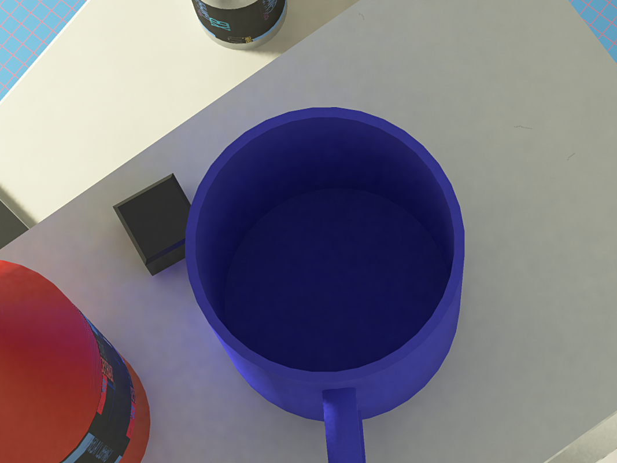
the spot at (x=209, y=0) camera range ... 1.31 m.
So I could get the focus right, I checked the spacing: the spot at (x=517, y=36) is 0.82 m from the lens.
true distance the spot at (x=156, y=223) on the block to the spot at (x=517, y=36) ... 0.15 m.
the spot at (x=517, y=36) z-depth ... 0.82 m.
